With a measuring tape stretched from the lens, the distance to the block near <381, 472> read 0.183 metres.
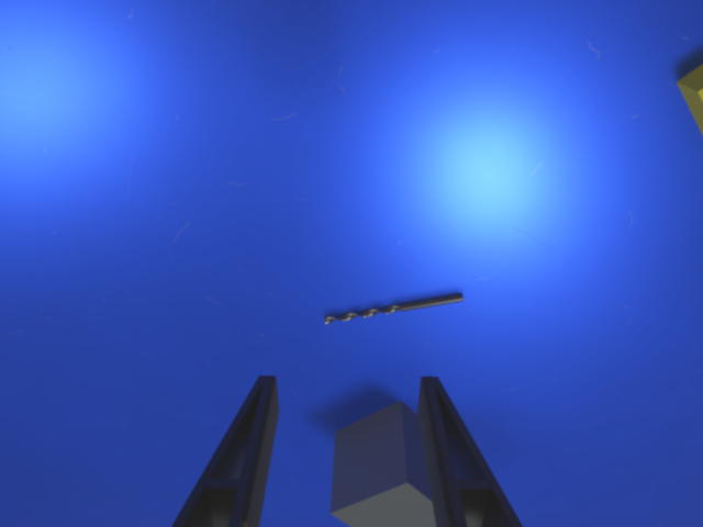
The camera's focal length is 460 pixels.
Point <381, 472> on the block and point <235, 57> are 0.156 metres apart.
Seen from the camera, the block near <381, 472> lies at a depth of 0.183 metres.
